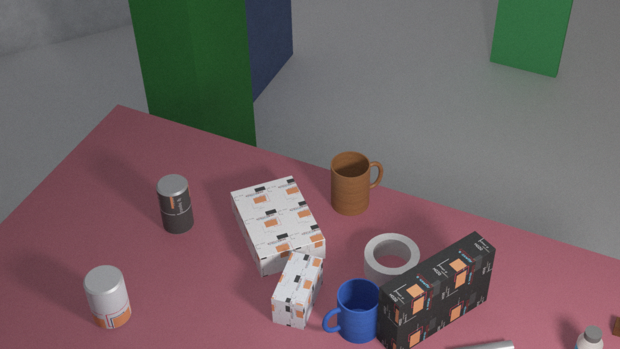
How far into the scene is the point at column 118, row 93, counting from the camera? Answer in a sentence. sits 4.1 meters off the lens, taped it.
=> The point at column 118, row 93 is at a depth of 4.1 meters.
